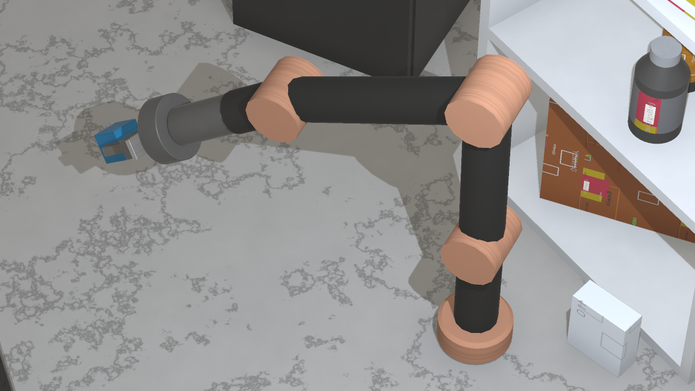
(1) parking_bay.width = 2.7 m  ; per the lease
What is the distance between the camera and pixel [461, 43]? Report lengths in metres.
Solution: Along the camera's viewing axis, pixel [461, 43] is 2.83 m out.
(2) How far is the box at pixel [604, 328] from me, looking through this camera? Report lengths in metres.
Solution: The depth of the box at pixel [604, 328] is 2.49 m.
